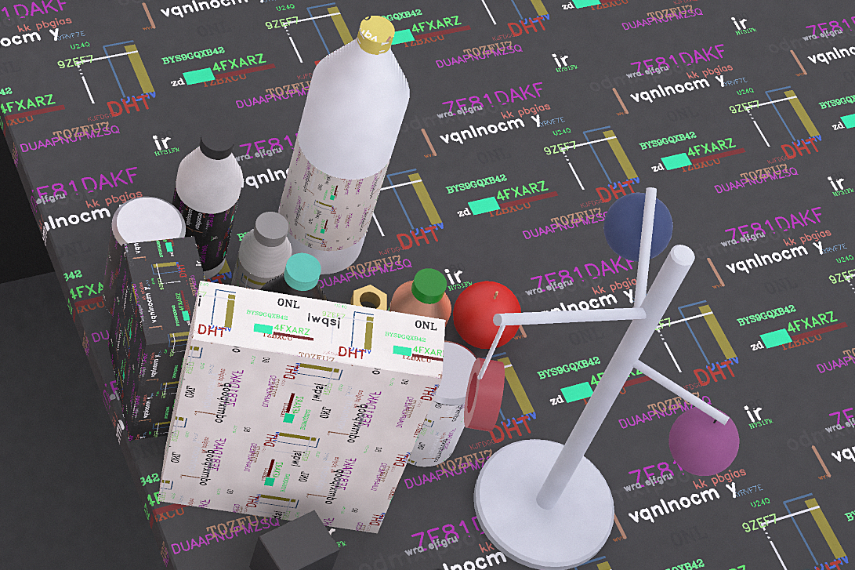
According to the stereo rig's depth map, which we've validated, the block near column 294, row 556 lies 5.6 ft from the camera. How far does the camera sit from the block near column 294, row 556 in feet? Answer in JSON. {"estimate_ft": 5.6}
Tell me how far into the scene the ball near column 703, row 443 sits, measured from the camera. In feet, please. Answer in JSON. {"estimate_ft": 5.3}
